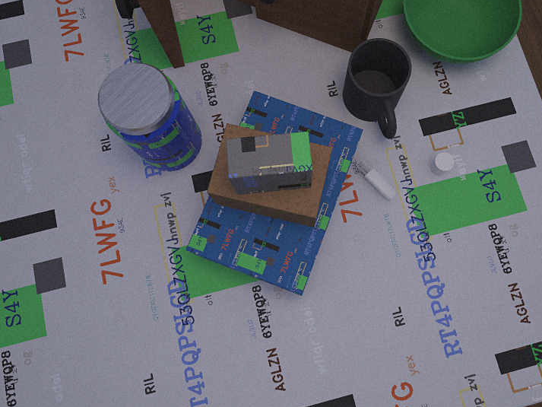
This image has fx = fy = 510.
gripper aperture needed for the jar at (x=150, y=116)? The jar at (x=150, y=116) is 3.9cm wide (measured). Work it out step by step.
Actual size = 3.9 cm, as given
No estimate is needed, so the answer is 3.9 cm.
